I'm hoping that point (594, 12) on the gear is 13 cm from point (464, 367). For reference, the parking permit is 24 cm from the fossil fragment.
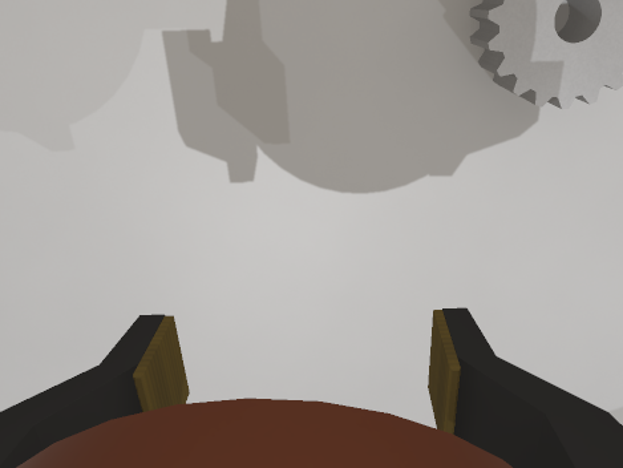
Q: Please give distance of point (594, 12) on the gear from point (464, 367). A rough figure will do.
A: Going straight from point (594, 12) on the gear to point (464, 367) covers 10 cm.
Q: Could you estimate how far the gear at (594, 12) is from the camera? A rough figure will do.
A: The depth of the gear at (594, 12) is 13 cm.
